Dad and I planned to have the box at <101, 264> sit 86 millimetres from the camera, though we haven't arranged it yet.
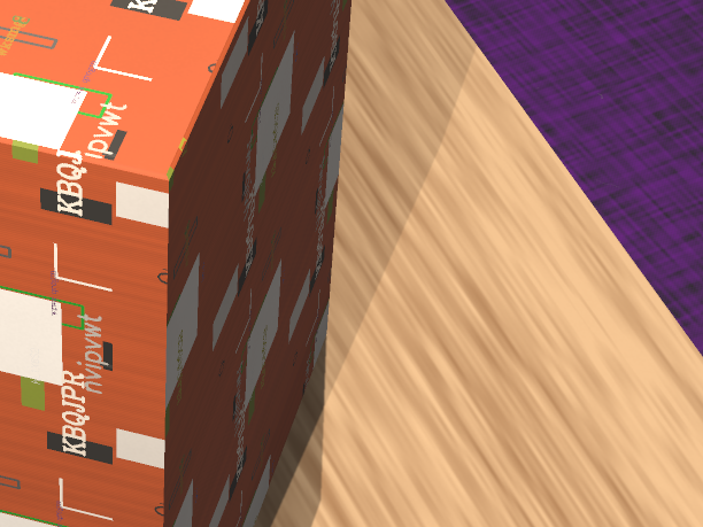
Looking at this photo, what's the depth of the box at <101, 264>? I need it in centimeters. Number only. 60.6
